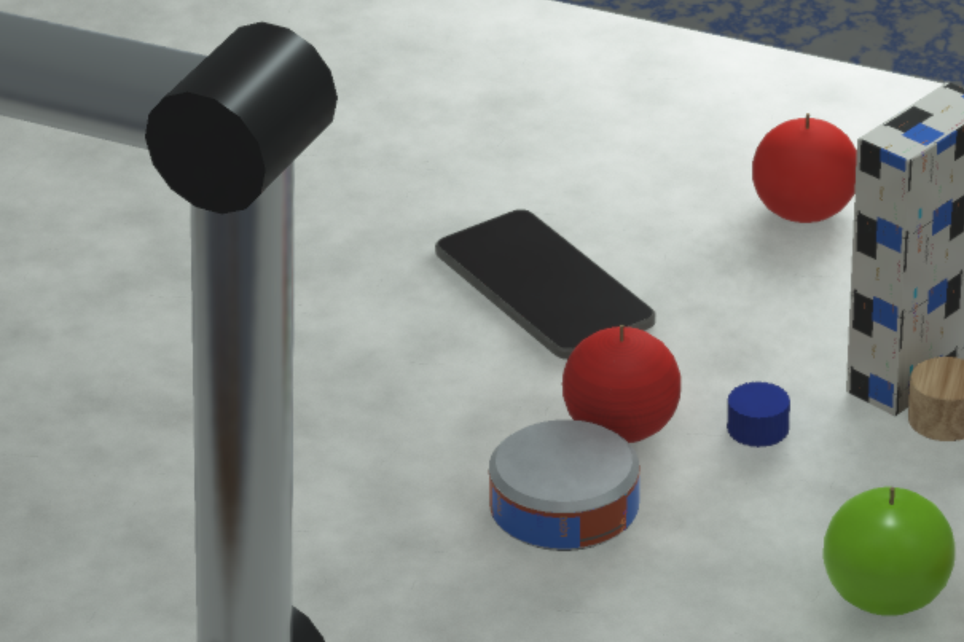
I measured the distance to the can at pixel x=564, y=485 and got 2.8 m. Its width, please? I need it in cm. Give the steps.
Depth ≈ 280.0 cm (from the question)
Edge pixels: (489, 485), (638, 485)
Span in pixels = 638 − 489 = 149 px
Focal length ≈ 3800 px
Real span = depth × span in pixels ÷ focal length = 280.0 × 149 ÷ 3800 = 11.0 cm
